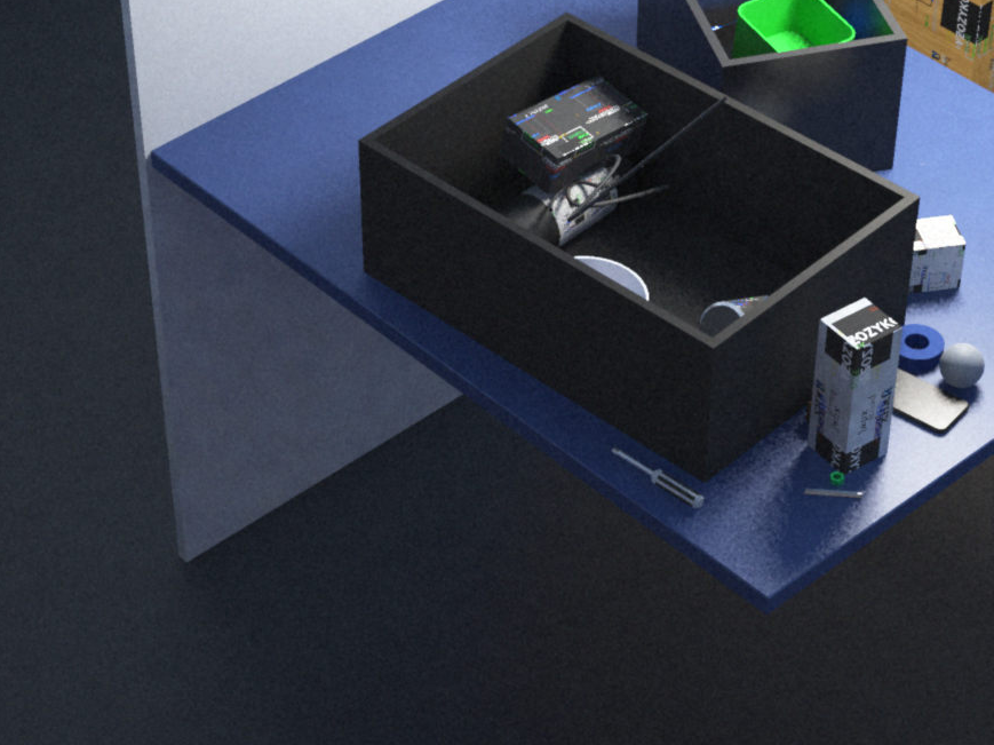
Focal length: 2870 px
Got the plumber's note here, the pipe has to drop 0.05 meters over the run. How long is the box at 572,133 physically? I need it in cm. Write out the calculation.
Distance ≈ 384.7 cm
Edges: (511, 164), (633, 103)
Apparent span = sqrt((633 - 511)^2 + (164 - 103)^2) = 136 px
True span = distance * apparent span / focal length = 384.7 * 136 / 2870 = 18.2 cm
